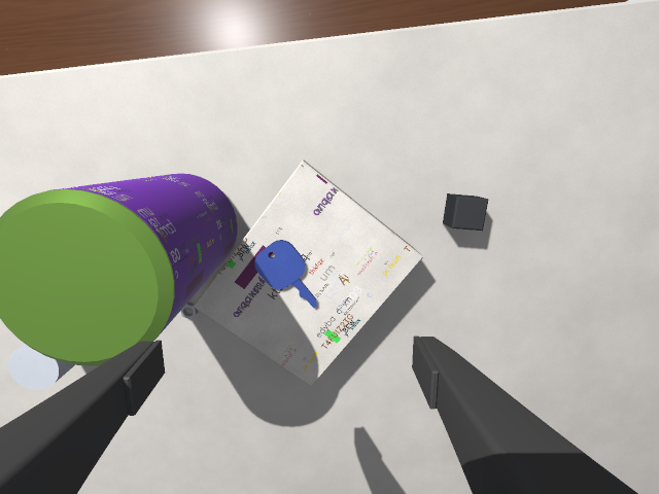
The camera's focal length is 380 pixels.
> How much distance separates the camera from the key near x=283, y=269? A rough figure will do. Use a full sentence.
The camera is separated from the key near x=283, y=269 by 23 centimeters.
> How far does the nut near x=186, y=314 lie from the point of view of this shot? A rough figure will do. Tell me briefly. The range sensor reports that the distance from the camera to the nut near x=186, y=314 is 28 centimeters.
The depth of the nut near x=186, y=314 is 28 centimeters.
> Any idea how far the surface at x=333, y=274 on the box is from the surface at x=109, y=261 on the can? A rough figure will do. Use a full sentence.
Going straight from the surface at x=333, y=274 on the box to the surface at x=109, y=261 on the can covers 14 centimeters.
